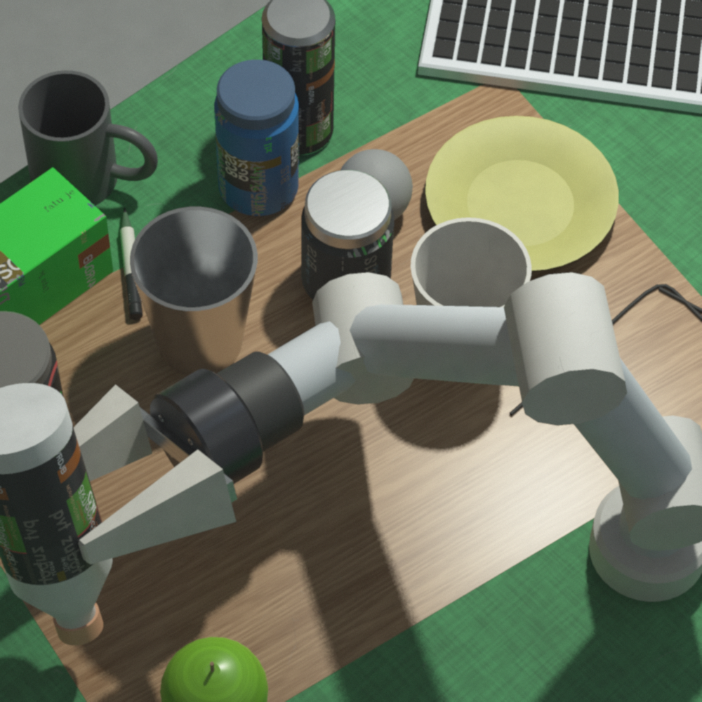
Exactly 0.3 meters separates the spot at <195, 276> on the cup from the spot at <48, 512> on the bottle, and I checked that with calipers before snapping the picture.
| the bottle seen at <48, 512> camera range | 1.29 meters |
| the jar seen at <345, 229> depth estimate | 1.49 meters |
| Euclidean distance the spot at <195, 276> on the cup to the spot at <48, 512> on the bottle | 0.3 meters |
